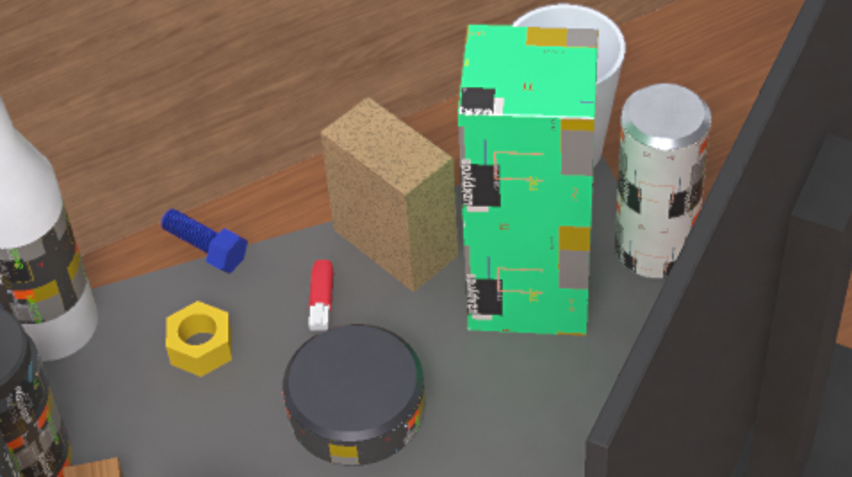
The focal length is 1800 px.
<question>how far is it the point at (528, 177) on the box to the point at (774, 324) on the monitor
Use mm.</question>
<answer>185 millimetres</answer>
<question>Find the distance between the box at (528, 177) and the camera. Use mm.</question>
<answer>1022 millimetres</answer>
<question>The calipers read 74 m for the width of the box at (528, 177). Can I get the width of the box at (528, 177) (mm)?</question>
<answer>About 74 millimetres, going by the photo. Is 74 m a typo?</answer>
